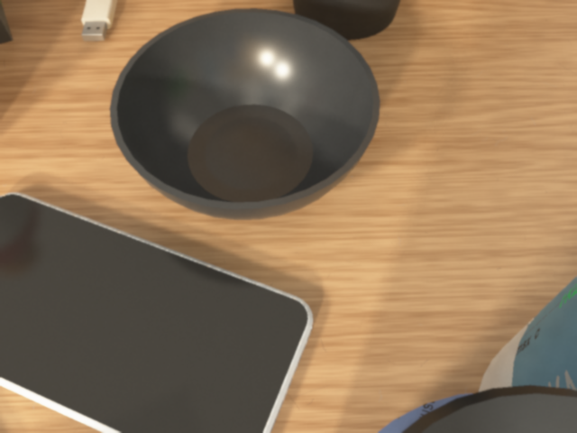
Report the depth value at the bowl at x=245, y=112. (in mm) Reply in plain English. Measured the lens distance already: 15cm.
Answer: That's 150 mm.
